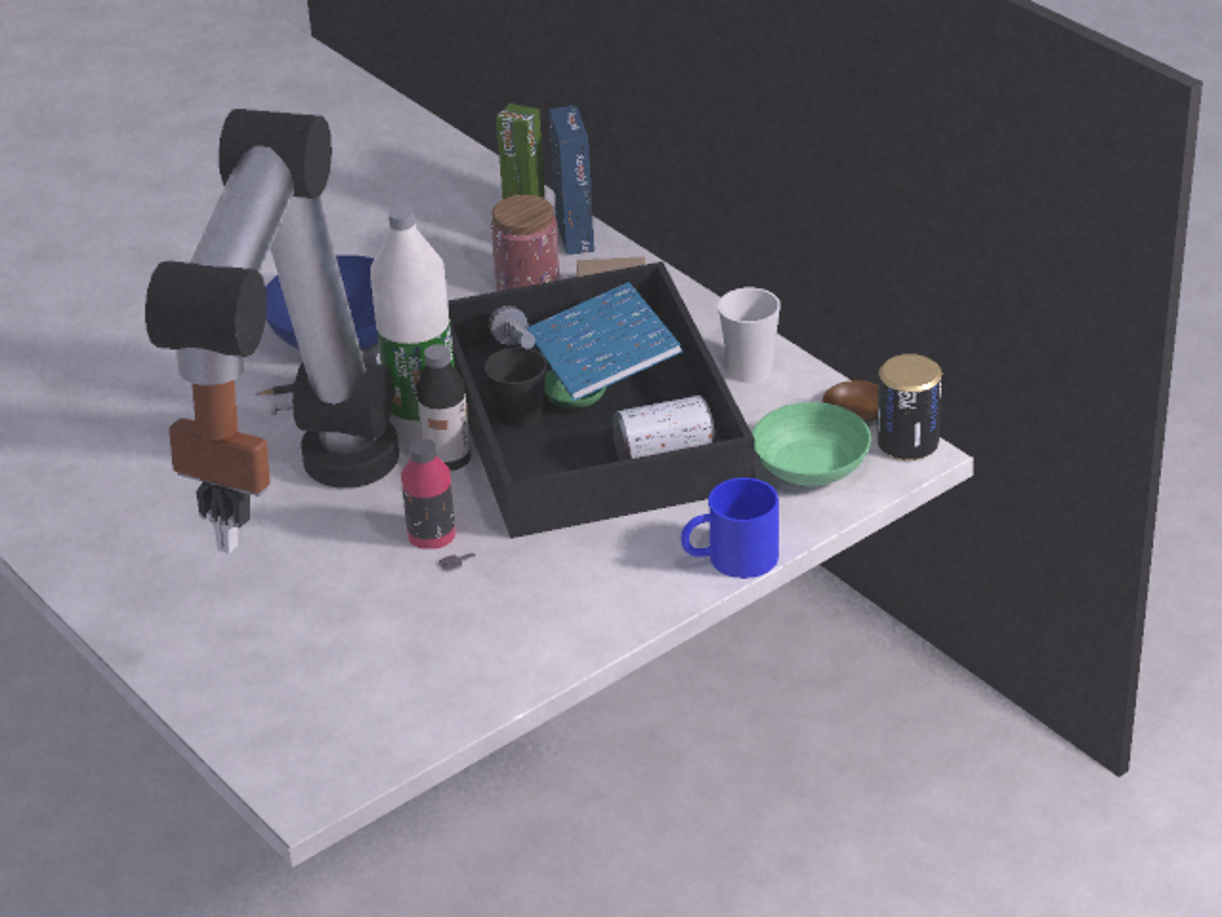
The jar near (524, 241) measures 8 cm across.
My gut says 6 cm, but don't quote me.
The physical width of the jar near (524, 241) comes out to 8 cm.
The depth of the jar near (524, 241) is 339 cm.
